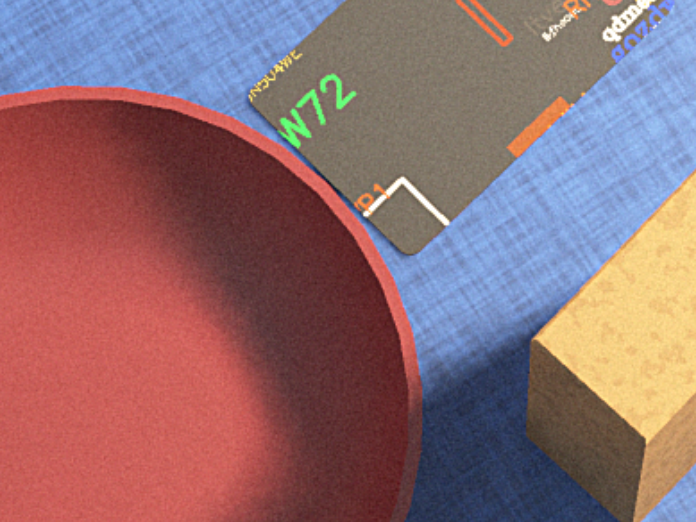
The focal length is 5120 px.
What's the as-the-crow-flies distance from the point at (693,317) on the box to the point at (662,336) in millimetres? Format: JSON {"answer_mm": 8}
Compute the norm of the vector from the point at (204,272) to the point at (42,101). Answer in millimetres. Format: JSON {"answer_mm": 54}
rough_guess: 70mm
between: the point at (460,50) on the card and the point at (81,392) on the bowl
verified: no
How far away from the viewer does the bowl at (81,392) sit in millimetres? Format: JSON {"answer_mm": 1141}
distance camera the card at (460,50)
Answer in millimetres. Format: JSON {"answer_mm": 1162}
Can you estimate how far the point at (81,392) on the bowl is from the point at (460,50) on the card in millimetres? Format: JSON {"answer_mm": 117}
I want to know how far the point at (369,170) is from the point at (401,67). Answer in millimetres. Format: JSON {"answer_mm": 25}
